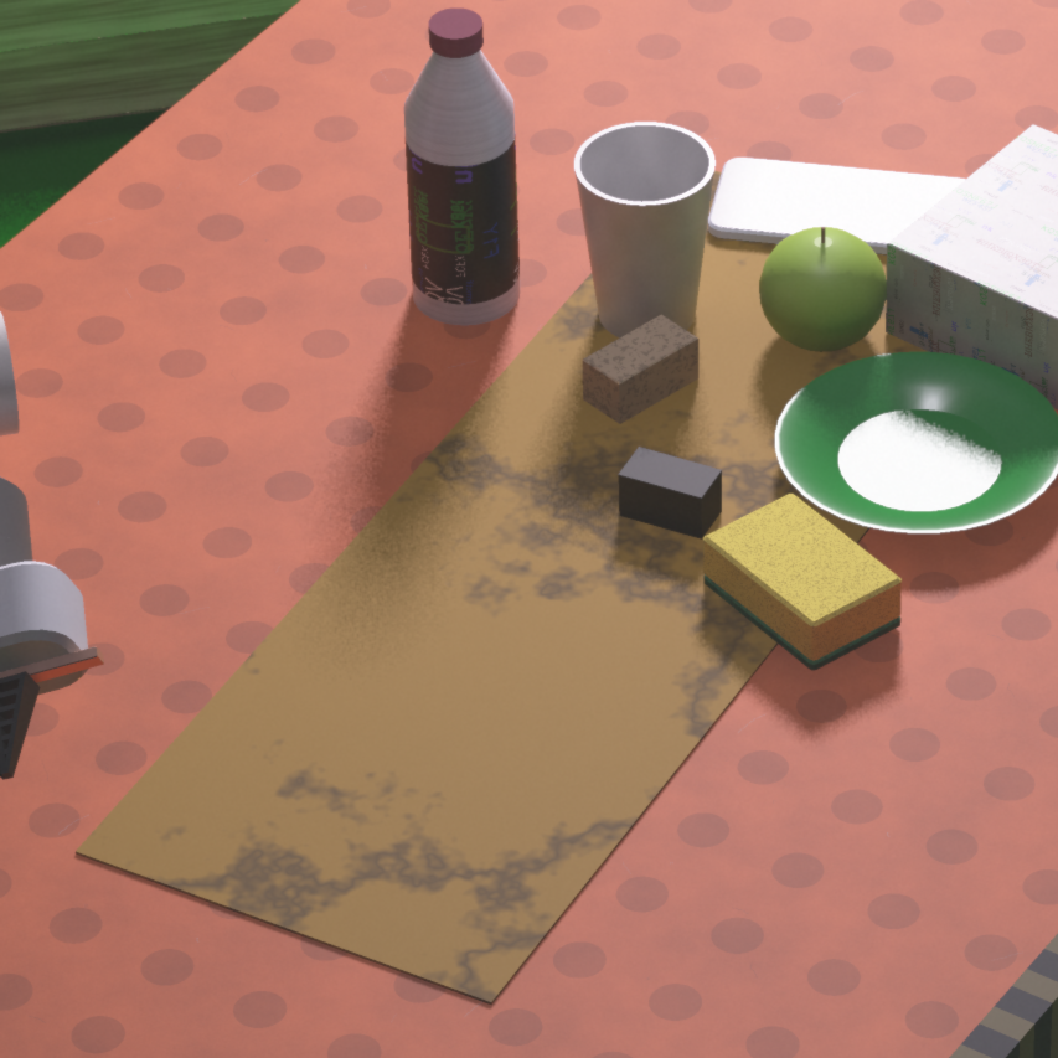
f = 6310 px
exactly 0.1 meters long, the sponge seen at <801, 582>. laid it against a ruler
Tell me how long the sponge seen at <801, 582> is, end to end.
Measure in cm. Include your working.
Real size = 10.0 cm, as given
There's nothing to calculate: the length is 10.0 cm.
